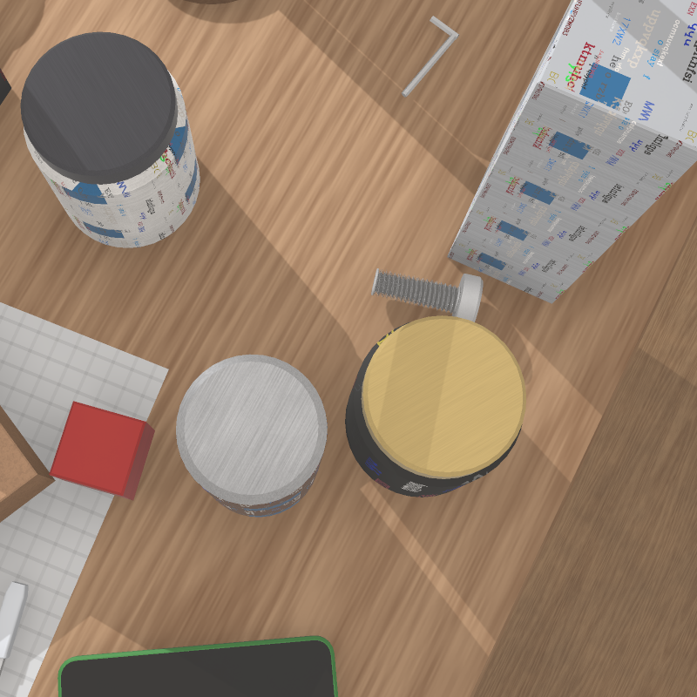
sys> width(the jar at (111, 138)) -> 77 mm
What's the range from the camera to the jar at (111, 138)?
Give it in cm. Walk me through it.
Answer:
True size ≈ 7.7 cm (given)
Opposite edges: (47, 181), (181, 97)
Size in pixels = √((181 − 47)² + (181 − 97)²) = 158 px
Focal length ≈ 1050 px
Depth = focal length × true size / size in pixels = 1050 × 7.7 / 158 = 51.2 cm
